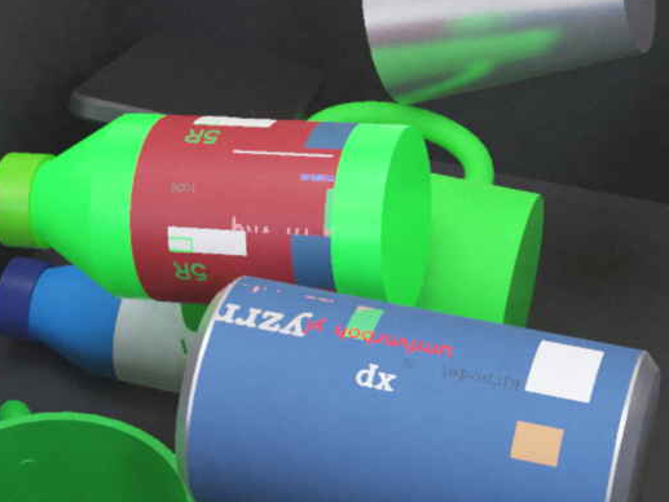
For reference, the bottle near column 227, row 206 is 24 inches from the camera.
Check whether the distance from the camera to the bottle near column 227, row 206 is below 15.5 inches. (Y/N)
N
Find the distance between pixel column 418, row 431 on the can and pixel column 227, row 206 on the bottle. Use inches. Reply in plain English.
It comes to 4.2 inches.
